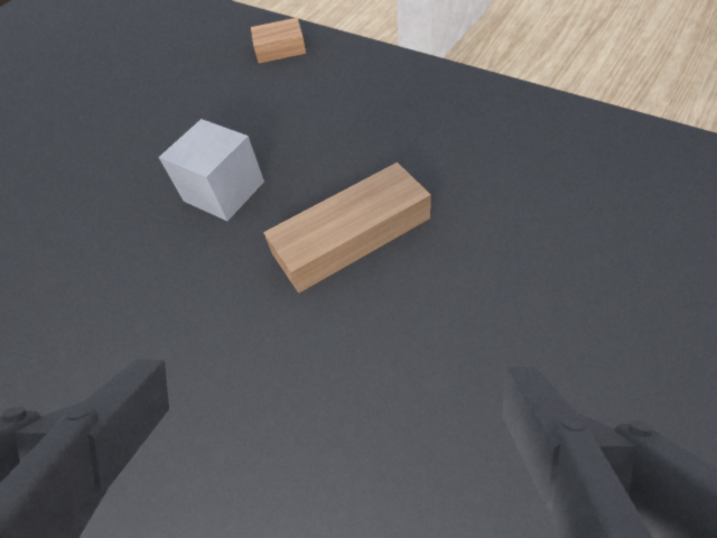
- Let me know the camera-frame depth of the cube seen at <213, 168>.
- 15.4 inches
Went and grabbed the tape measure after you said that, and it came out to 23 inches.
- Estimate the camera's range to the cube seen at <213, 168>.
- 23 inches
